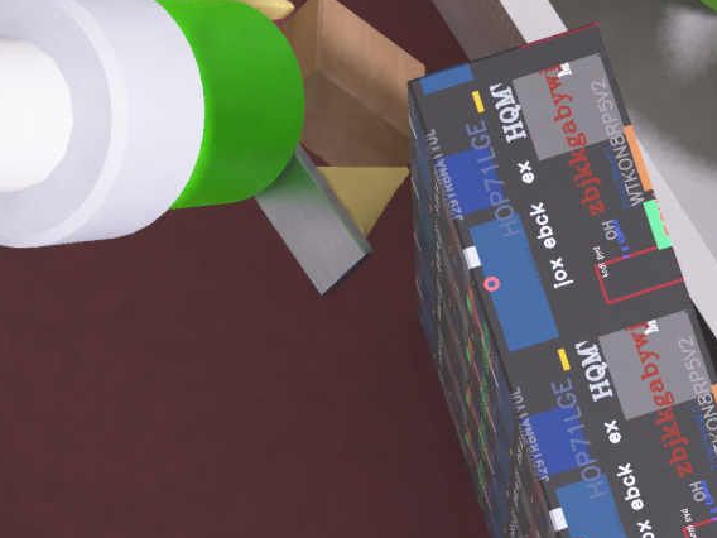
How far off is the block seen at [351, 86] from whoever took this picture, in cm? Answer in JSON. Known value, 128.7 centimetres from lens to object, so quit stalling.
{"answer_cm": 128.7}
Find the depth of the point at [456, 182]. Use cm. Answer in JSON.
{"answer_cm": 109.2}
